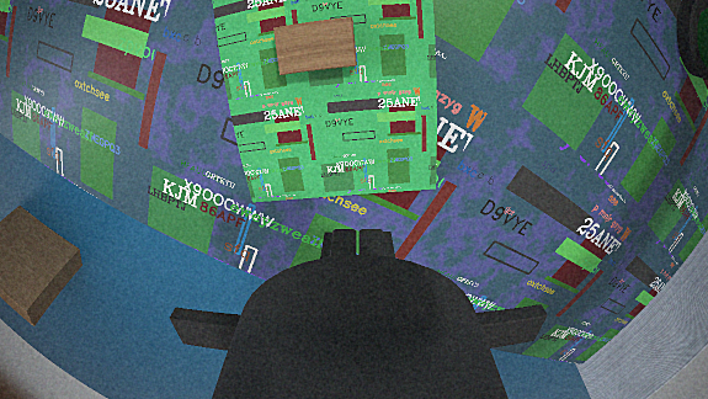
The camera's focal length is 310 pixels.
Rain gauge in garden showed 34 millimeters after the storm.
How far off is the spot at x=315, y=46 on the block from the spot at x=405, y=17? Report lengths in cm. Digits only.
5.9
